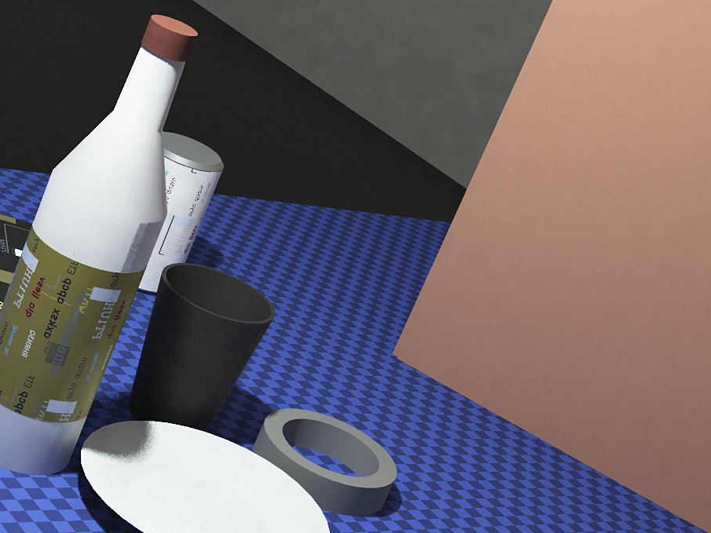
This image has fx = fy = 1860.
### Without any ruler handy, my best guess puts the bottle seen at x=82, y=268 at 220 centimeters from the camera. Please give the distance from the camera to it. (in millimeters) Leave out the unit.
1140

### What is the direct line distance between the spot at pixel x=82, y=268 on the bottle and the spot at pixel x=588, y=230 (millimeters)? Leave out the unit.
542

